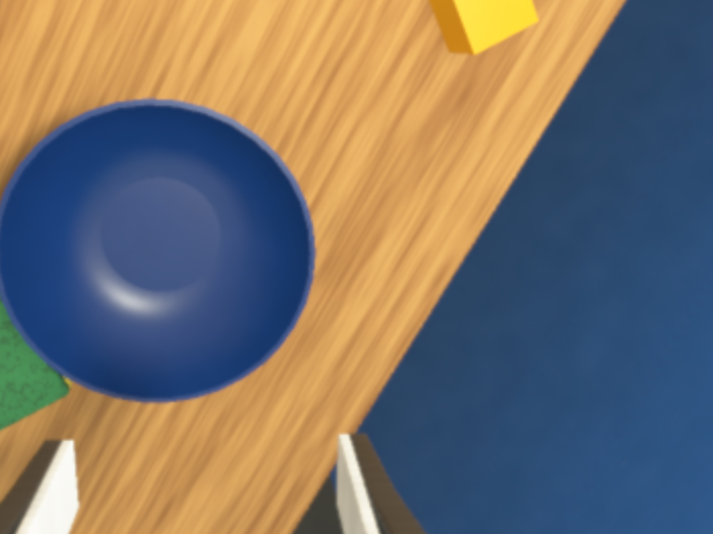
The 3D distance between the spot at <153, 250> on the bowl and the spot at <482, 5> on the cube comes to 23 cm.
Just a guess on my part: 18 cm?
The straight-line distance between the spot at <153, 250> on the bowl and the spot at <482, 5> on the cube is 23 cm.
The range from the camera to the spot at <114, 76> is 37 cm.
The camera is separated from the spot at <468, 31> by 37 cm.
